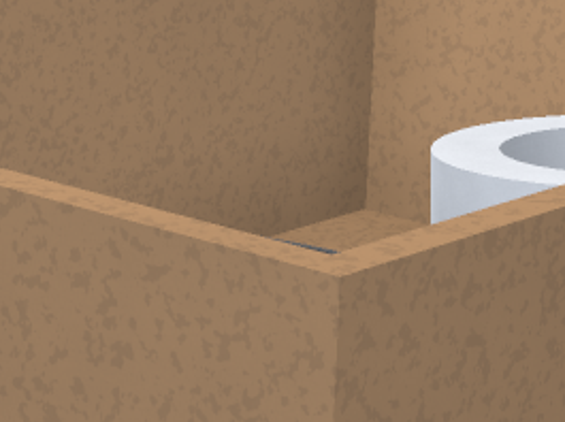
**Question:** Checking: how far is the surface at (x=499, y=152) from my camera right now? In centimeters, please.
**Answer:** 74.6

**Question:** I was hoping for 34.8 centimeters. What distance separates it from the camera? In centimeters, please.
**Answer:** 74.6

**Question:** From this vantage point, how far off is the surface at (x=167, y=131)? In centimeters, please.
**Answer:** 89.4

